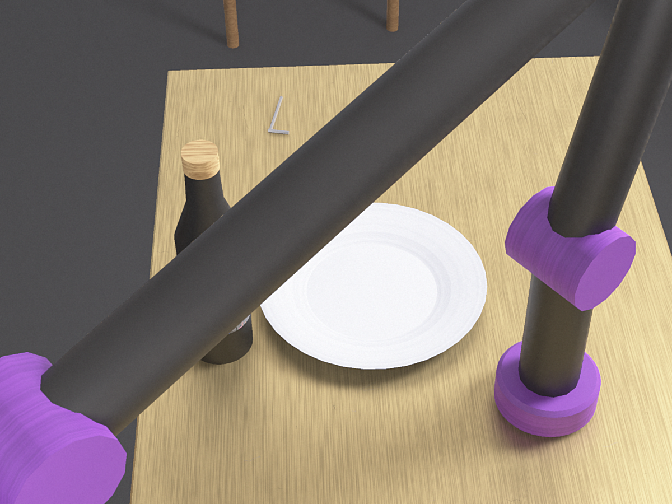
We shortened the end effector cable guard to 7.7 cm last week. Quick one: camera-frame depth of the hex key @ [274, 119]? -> ~141.2 cm
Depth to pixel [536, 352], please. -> ~106 cm
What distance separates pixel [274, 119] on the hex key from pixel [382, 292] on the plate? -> ~28.9 cm
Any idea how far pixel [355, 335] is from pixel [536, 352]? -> ~19.5 cm
